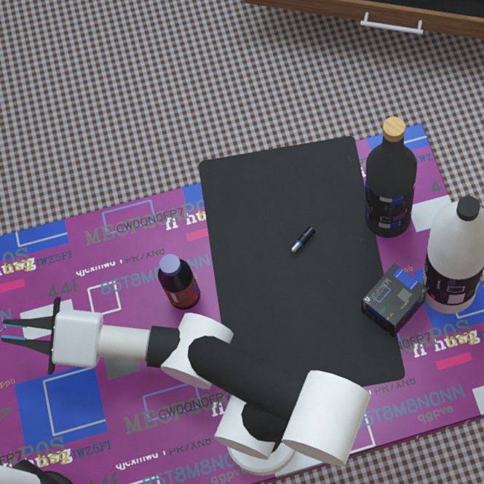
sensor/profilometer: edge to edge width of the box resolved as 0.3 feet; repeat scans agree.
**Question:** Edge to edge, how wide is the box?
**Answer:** 0.3 feet

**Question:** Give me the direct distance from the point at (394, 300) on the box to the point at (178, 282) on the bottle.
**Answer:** 1.1 feet

